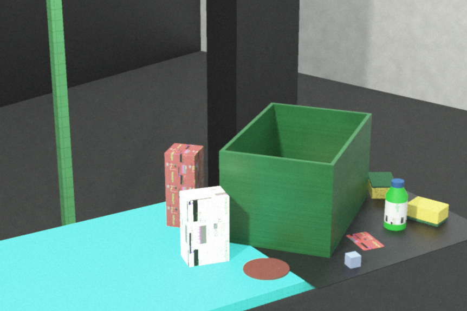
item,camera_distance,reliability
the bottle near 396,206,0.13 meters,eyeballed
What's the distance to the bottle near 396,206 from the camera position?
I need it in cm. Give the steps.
Real size ≈ 12.4 cm
Edge pixels: (394, 230), (397, 178)
Size in the image = sqrt((397 - 394)^2 + (230 - 178)^2) = 52 px
Focal length ≈ 1010 px
Depth = focal length * real size / size in the image = 1010 * 12.4 / 52 = 240.8 cm
